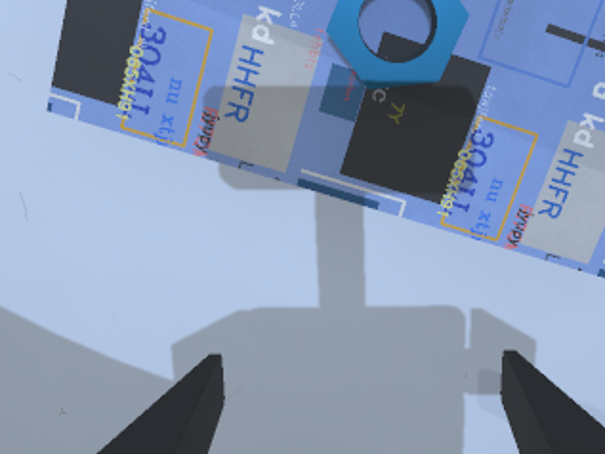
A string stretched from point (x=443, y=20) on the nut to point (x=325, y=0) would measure 0.036 metres.
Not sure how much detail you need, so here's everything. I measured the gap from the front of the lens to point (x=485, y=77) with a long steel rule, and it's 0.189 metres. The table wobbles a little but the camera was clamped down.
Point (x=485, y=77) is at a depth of 0.189 metres.
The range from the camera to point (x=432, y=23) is 0.182 metres.
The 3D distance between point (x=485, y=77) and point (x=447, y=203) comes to 0.04 metres.
